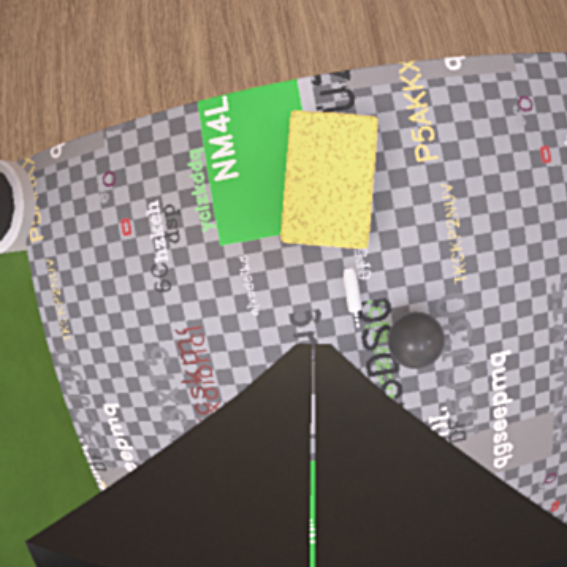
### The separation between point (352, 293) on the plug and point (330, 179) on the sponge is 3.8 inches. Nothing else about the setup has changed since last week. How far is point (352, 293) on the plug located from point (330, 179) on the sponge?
3.8 inches

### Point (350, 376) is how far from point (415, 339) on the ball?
approx. 8.3 inches

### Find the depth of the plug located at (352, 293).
approx. 13.3 inches

